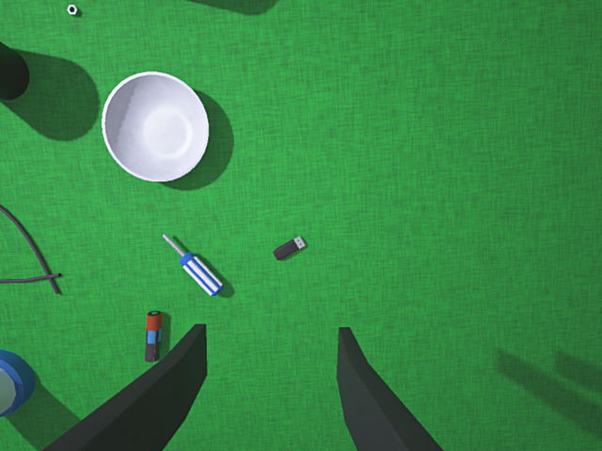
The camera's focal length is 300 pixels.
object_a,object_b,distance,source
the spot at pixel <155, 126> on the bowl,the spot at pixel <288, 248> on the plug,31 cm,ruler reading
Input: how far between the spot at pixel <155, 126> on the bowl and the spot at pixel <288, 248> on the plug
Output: 31 cm
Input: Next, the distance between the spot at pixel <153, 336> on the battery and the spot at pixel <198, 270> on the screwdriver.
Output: 15 cm
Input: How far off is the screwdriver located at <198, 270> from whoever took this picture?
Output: 52 cm
